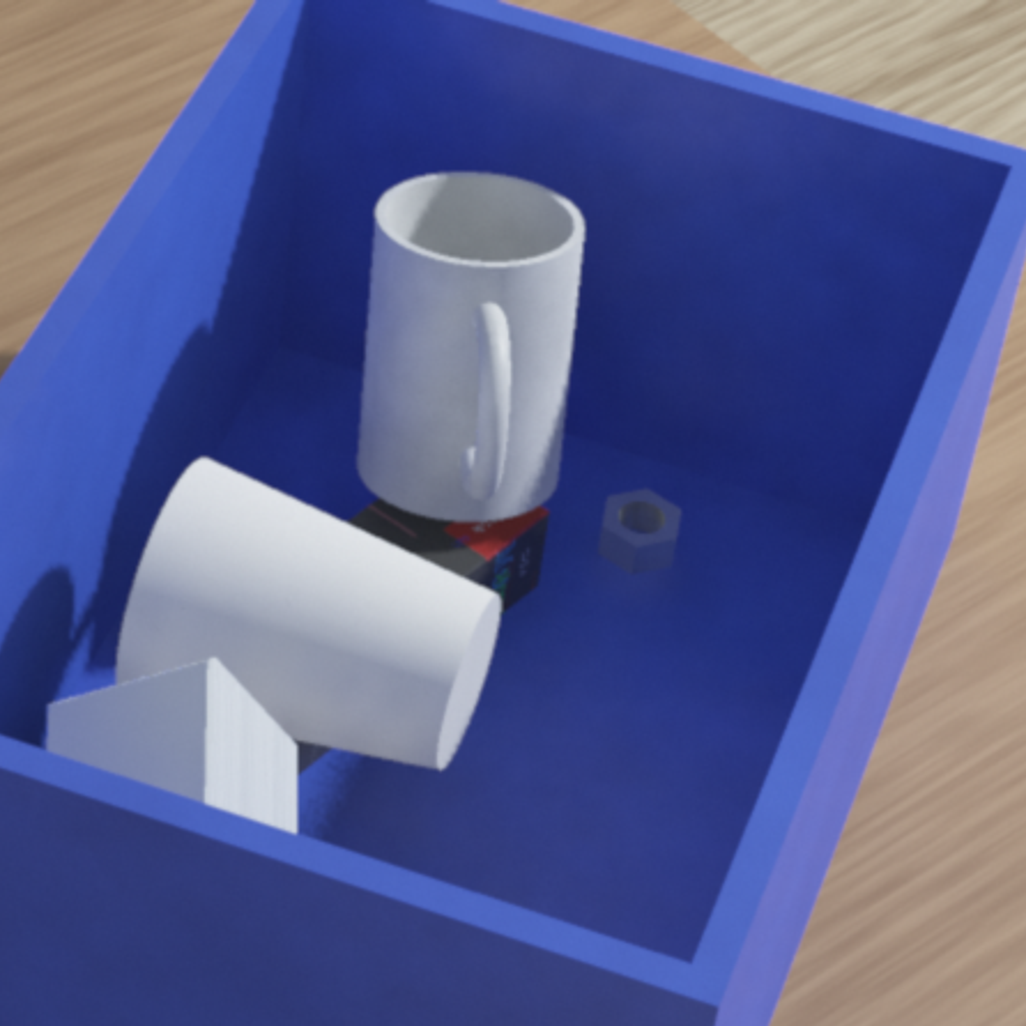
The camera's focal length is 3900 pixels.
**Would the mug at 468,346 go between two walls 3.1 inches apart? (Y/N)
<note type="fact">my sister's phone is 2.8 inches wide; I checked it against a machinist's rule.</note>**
Y

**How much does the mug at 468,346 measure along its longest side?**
4.5 inches

